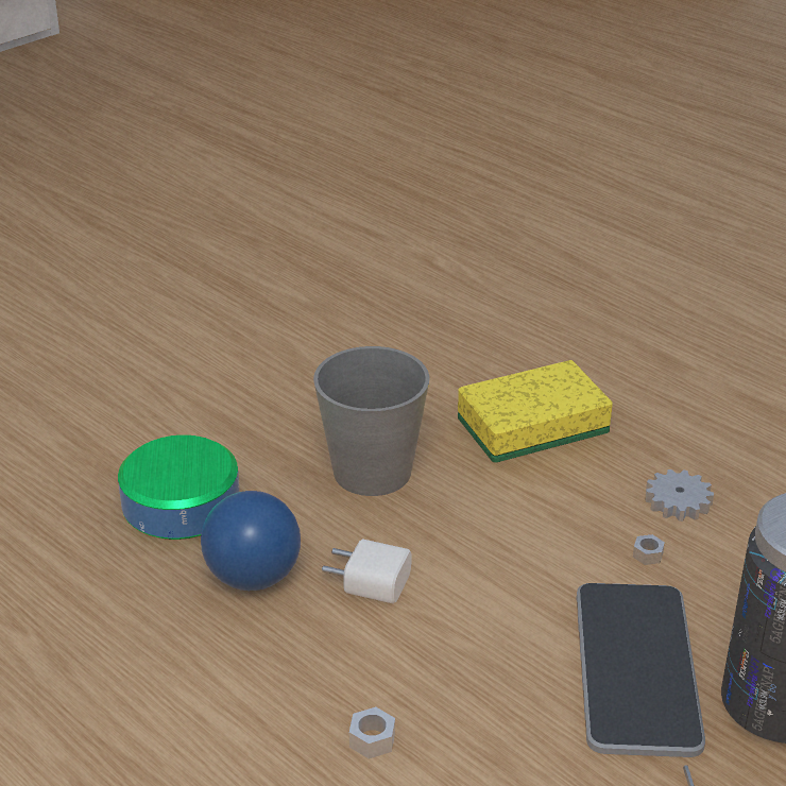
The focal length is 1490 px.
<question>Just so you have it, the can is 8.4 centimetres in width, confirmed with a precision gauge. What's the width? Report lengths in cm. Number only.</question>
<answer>8.4</answer>
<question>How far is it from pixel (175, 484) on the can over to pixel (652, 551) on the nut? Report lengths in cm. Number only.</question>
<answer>34</answer>
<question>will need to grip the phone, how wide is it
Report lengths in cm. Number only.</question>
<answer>7.1</answer>
